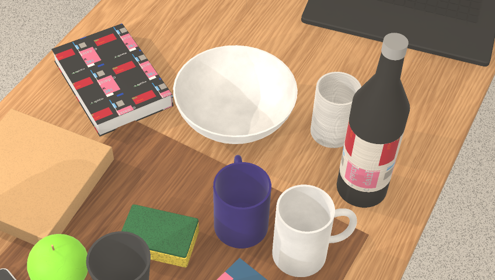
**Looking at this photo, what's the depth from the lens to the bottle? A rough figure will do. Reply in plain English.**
The bottle sits 40 inches from the camera.

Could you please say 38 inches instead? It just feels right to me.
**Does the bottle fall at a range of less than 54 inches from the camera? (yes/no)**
Yes

